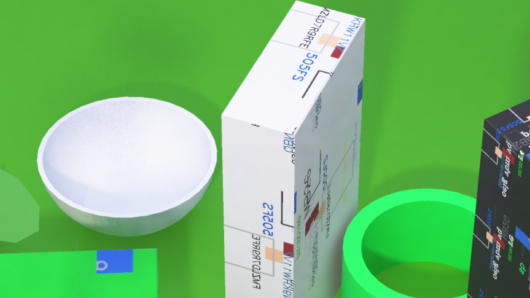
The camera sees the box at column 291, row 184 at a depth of 1.014m.
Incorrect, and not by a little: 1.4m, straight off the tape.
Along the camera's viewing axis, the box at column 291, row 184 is 1.4m out.
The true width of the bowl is 0.137m.
